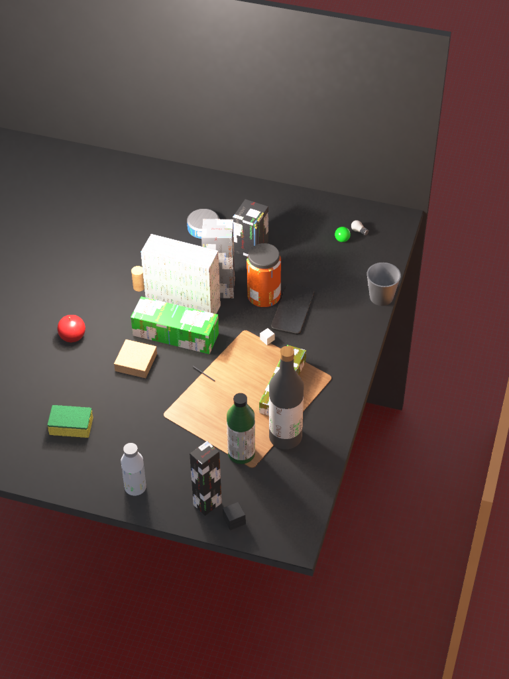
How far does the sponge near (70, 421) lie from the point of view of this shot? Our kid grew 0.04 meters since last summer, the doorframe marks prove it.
3.02 meters
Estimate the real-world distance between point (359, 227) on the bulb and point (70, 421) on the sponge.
0.95 meters
